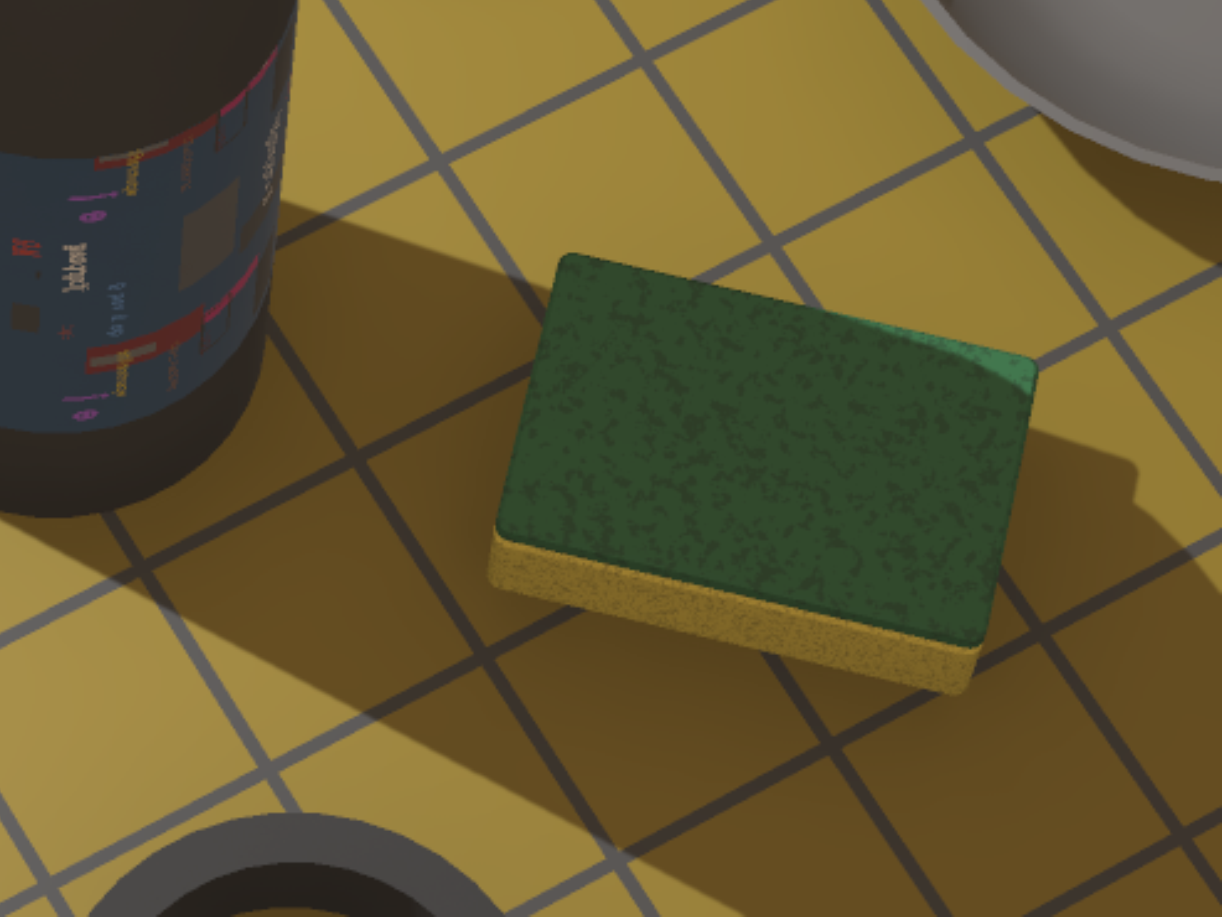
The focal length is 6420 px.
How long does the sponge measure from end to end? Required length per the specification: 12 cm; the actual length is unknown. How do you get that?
Distance ≈ 127.3 cm
Edges: (521, 417), (1007, 529)
Size in the image = √((1007 - 521)² + (529 - 417)²) = 499 px
Actual size = distance · size in the image / focal length = 127.3 · 499 / 6420 = 9.9 cm
